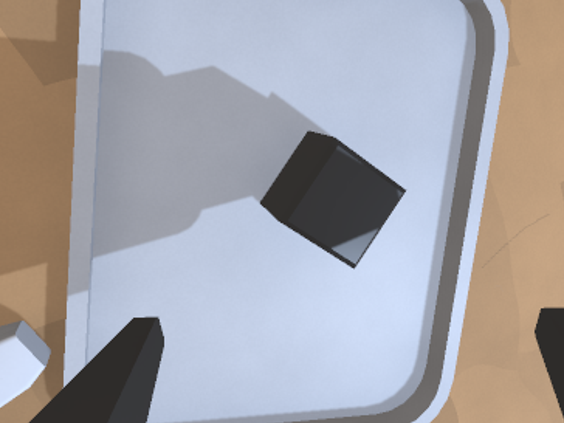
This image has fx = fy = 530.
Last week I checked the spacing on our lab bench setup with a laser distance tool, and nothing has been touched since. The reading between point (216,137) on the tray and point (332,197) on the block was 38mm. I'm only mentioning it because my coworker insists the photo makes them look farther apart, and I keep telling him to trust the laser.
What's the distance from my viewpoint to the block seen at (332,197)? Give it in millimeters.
About 132mm
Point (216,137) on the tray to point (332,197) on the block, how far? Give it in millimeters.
38mm
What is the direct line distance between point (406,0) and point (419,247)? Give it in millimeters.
About 77mm
